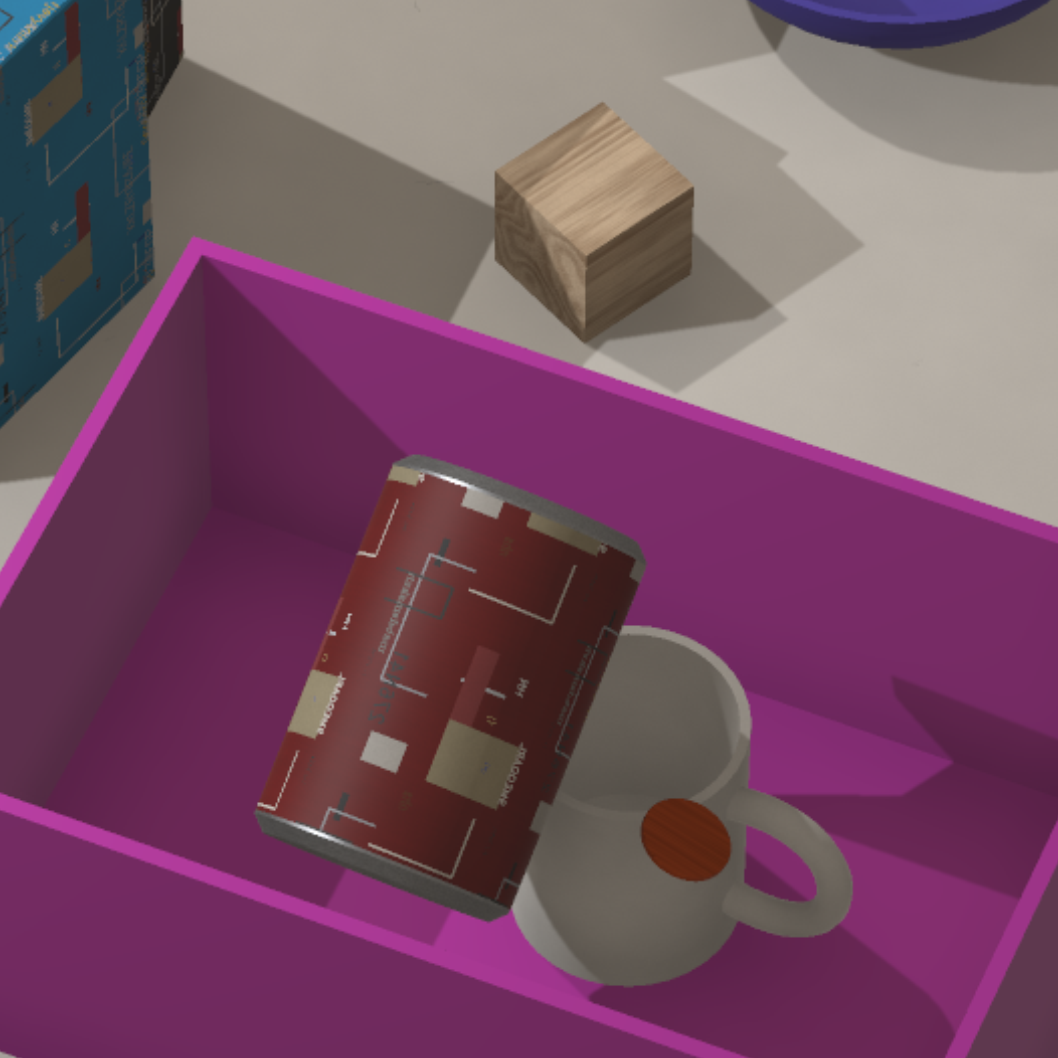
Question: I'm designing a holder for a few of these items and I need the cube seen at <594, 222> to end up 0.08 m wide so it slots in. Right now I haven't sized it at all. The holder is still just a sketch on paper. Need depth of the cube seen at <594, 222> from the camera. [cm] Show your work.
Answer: Actual size ~ 6.0 cm
Edge pixels: (512, 275), (675, 168)
Size in the image = sqrt((675 - 512)**2 + (275 - 168)**2) = 195 px
Focal length ~ 8750 px
Distance = focal length * actual size / size in the image = 8750 * 6.0 / 195 = 269.2 cm
